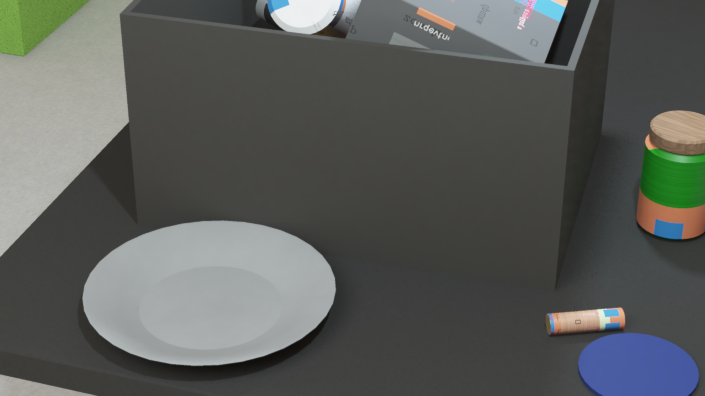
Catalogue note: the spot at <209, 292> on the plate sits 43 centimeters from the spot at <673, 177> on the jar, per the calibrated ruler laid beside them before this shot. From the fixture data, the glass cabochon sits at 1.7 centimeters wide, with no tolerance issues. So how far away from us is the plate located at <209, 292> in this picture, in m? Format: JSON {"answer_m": 1.32}
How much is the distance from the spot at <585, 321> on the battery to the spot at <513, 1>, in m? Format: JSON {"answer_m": 0.29}
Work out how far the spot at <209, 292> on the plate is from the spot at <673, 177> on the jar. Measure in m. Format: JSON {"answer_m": 0.43}
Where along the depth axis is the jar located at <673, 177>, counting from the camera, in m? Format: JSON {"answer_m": 1.36}
